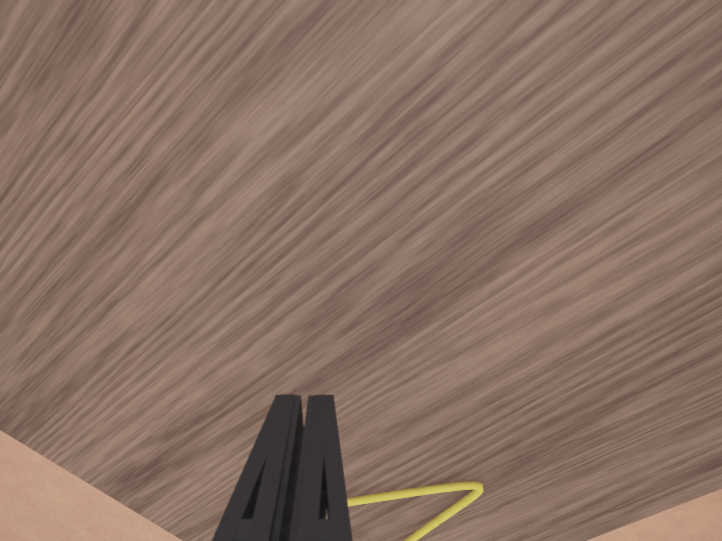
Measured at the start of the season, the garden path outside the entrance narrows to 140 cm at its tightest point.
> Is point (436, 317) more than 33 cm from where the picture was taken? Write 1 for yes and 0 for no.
0
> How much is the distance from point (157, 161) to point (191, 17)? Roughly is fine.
roughly 6 cm
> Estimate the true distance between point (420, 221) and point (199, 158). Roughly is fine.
roughly 10 cm
